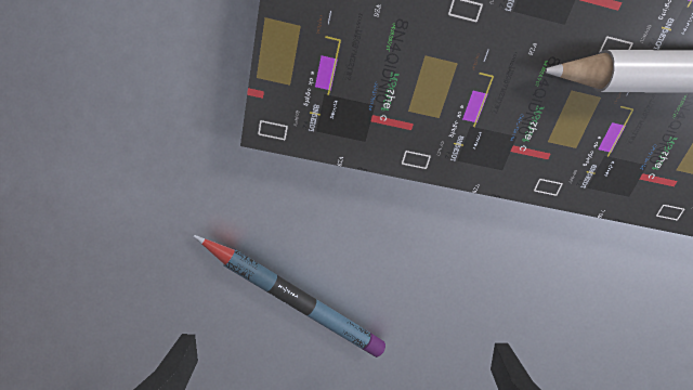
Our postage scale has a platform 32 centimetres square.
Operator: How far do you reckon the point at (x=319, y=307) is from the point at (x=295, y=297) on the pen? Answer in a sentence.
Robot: In the real scene, the point at (x=295, y=297) on the pen and the point at (x=319, y=307) are separated by 1.3 centimetres, point to point.
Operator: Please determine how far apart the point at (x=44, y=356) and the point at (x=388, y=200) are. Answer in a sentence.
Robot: The straight-line distance between the point at (x=44, y=356) and the point at (x=388, y=200) is 18.4 centimetres.
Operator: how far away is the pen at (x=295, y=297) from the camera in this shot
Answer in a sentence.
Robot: Seen from the camera, the pen at (x=295, y=297) lies at a depth of 20.3 centimetres.
